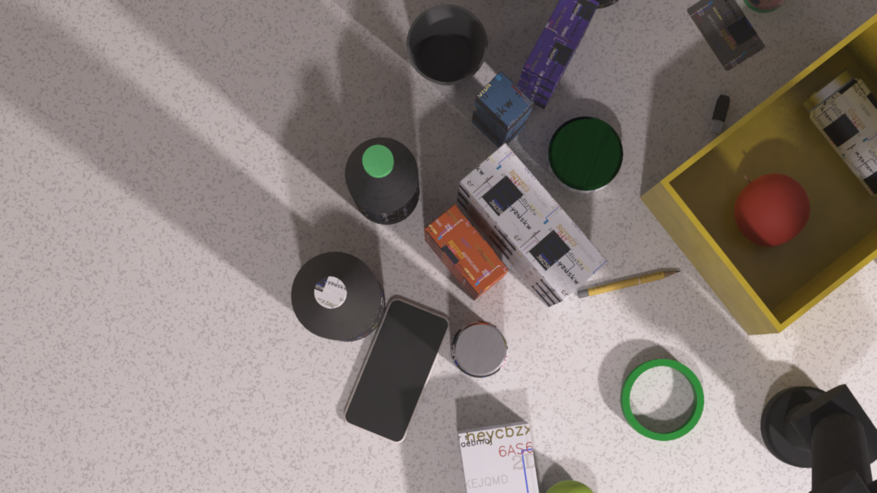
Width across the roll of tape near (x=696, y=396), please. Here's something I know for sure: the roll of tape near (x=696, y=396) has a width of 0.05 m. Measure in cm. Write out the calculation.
Real span ≈ 5.0 cm (your figure)
So the width is 5.0 cm.
